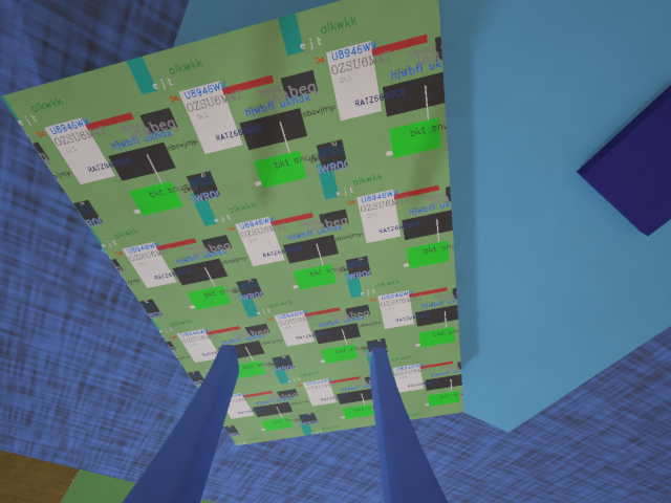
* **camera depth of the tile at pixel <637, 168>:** 0.155 m
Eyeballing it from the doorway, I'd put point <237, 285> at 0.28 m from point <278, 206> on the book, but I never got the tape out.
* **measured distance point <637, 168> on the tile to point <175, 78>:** 0.195 m
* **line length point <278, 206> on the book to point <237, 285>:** 0.047 m
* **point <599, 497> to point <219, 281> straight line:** 0.407 m
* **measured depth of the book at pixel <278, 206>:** 0.145 m
